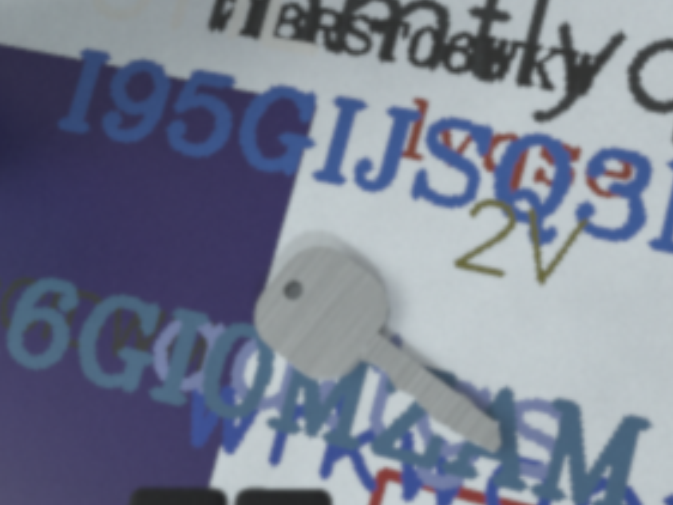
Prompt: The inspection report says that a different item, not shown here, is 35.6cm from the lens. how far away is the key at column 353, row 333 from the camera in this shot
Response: 27.1cm

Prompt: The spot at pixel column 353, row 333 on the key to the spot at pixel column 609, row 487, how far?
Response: 5.6cm

